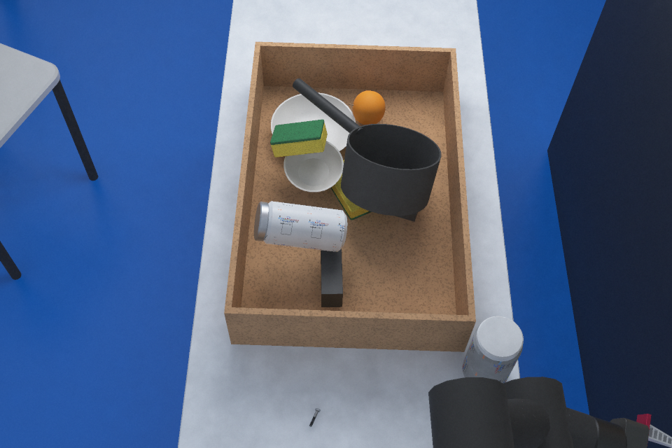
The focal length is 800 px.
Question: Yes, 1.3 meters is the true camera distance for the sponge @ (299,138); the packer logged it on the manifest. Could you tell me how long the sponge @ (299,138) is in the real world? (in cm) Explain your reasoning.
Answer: Distance = 130.0 cm (from the question)
Edges: (270, 142), (327, 135)
Size in the image = sqrt((327 - 270)^2 + (142 - 135)^2) = 57 px
True size = distance * size in the image / focal length = 130.0 * 57 / 800 = 9.3 cm
